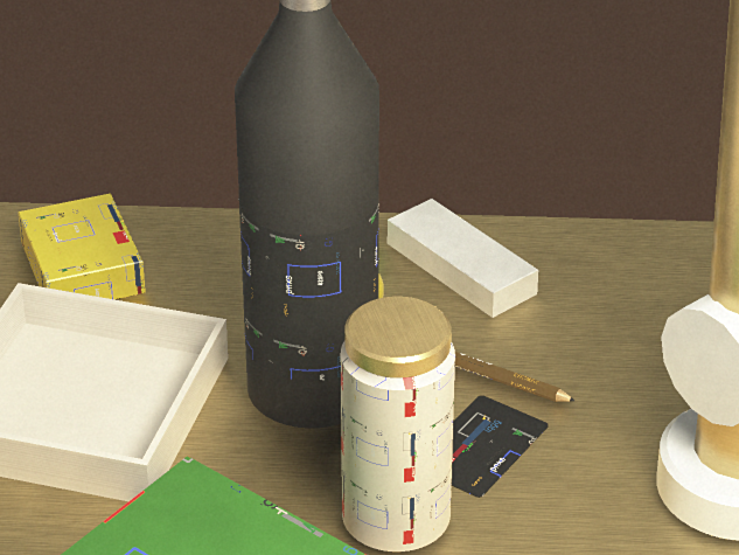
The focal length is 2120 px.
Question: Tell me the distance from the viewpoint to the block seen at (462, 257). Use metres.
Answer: 1.5 m

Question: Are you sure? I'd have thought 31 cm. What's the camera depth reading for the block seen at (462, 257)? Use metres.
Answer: 1.5 m

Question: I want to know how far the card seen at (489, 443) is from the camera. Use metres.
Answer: 1.37 m

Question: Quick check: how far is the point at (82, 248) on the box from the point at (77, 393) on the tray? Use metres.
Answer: 0.13 m

